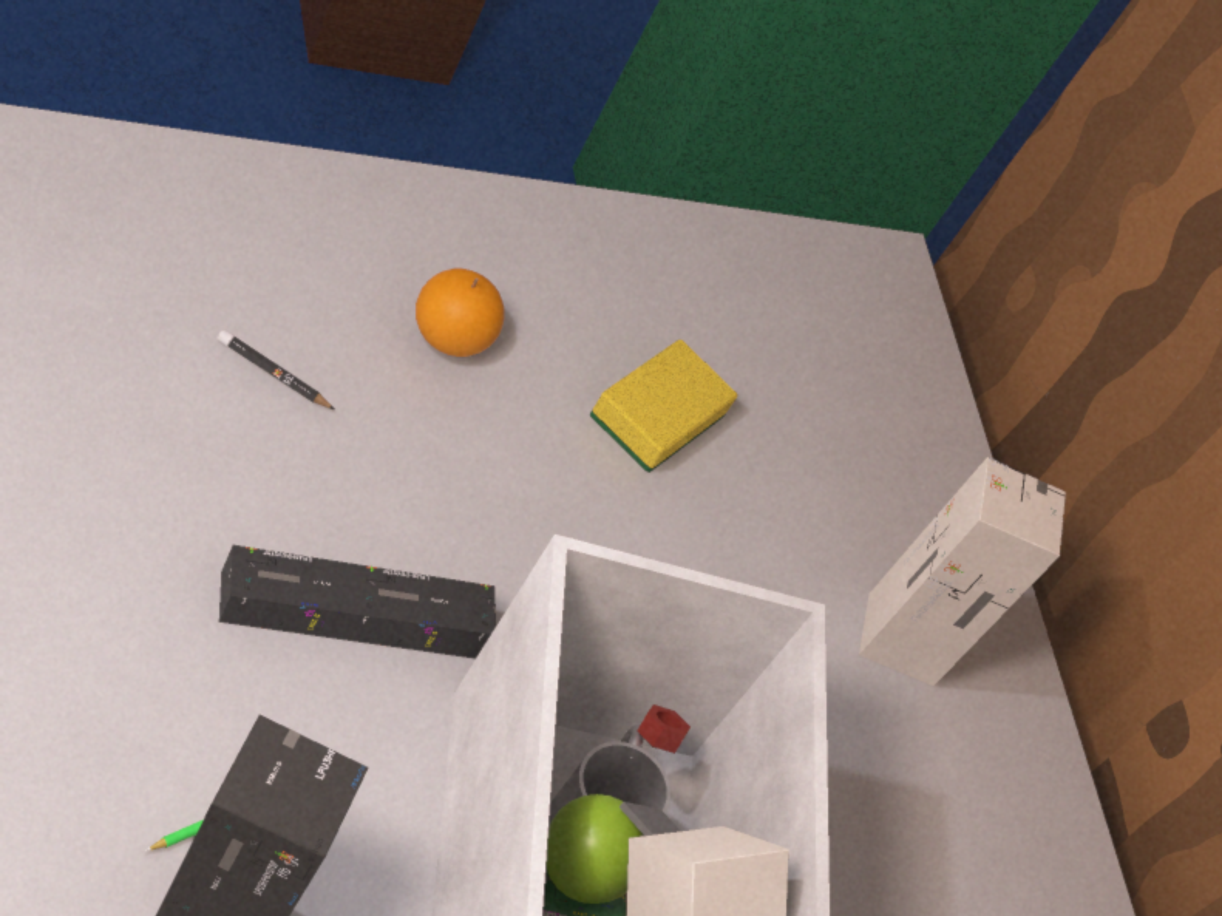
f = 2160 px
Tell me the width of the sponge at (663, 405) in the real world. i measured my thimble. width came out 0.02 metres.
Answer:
0.08 metres
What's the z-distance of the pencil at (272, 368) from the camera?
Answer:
Roughly 1.68 metres.
